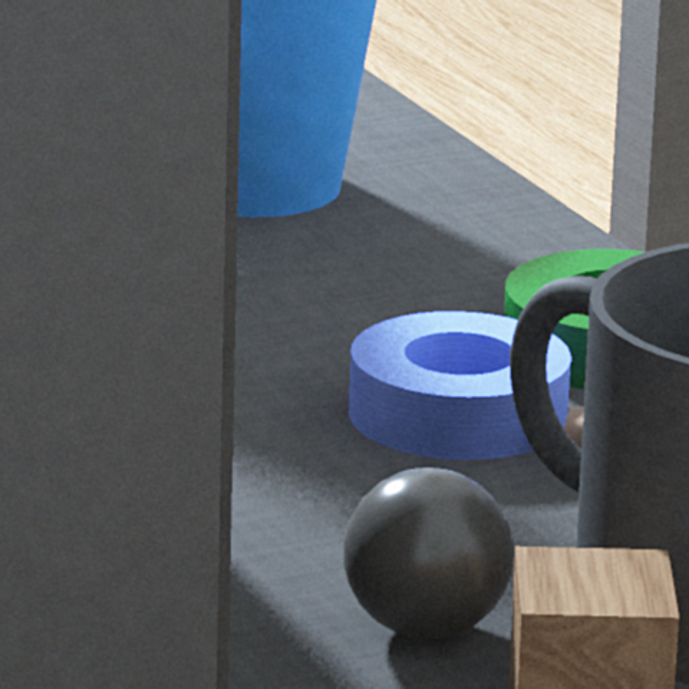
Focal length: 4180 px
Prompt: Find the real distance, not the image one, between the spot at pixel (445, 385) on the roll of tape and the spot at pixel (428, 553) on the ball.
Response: approx. 0.134 metres

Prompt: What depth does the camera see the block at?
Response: approx. 0.983 metres

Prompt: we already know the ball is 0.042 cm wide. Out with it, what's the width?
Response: Roughly 0.042 metres. The 0.042 cm figure must have the wrong number or unit.

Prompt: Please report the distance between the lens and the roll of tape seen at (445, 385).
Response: approx. 1.154 metres

